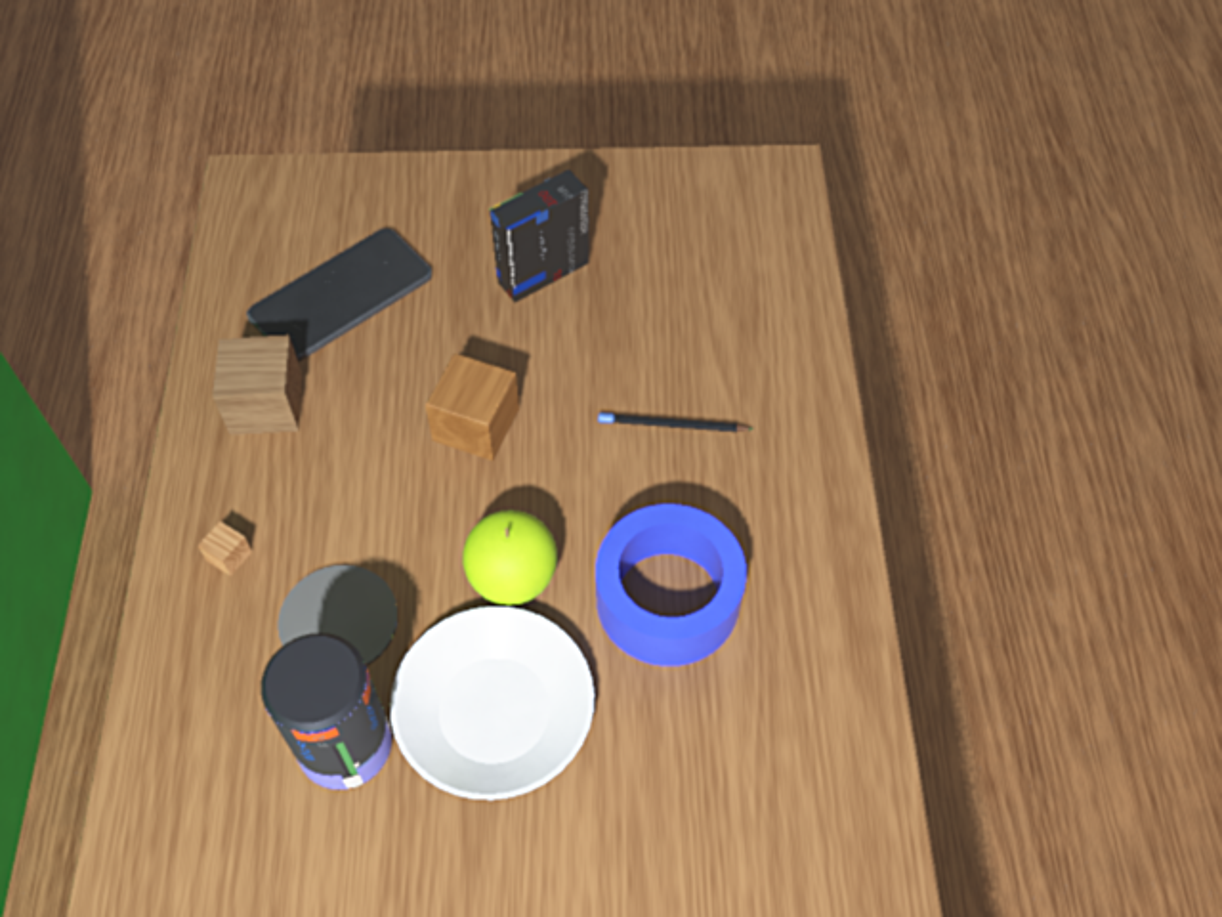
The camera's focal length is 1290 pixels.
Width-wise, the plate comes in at 140mm.
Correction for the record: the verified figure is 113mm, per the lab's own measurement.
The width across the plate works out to 113mm.
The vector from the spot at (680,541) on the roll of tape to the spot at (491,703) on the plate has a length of 149mm.
